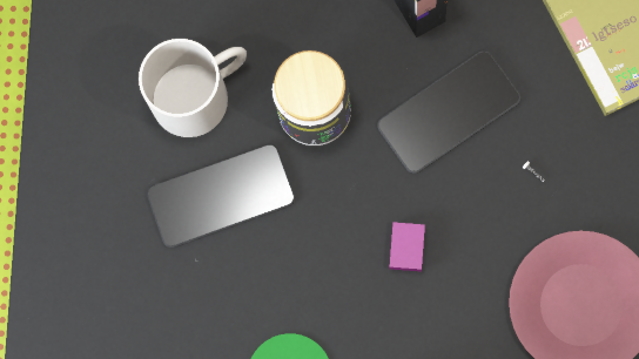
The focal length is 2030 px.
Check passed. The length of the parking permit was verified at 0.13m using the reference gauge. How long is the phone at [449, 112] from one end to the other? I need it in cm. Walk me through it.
Distance from the camera ≈ 230.4 cm
Endpoints: (392, 150), (505, 73)
Apparent size = √((505 - 392)² + (150 - 73)²) = 137 px
Physical size = distance from the camera × apparent size / focal length = 230.4 × 137 / 2030 = 15.5 cm
